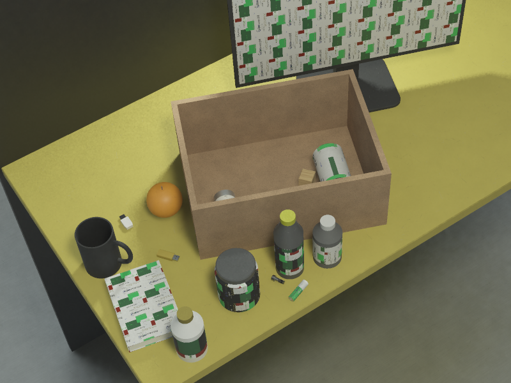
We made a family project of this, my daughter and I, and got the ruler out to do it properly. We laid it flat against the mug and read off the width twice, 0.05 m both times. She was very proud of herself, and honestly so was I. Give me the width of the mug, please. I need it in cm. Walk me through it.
Actual size = 5.0 cm (as stated)
So the width is 5.0 cm.
